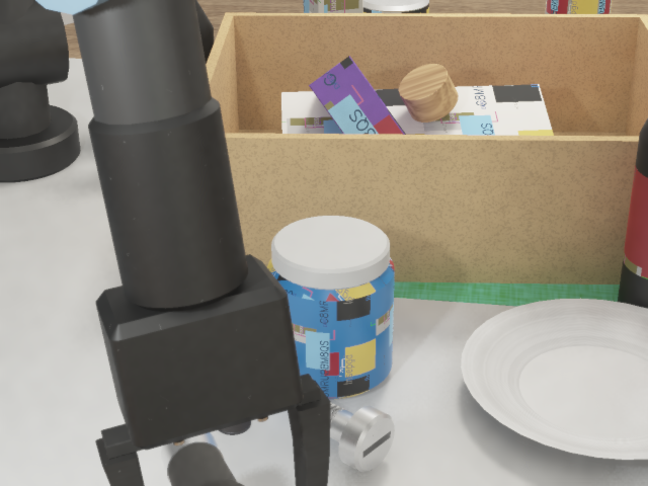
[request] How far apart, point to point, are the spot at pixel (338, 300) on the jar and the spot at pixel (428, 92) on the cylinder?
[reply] about 29.4 centimetres
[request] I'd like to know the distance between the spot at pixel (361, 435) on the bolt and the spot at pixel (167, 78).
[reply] about 33.6 centimetres
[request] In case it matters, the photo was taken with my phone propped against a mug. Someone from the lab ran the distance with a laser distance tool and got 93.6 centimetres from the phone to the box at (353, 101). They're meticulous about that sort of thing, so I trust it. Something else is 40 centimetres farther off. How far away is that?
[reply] 133.6 centimetres
